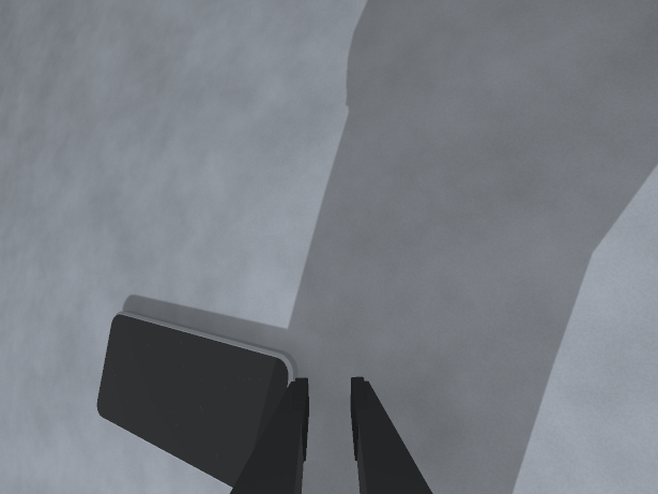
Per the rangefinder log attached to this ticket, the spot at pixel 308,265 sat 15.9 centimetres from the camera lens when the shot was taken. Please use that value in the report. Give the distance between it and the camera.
15.9 centimetres
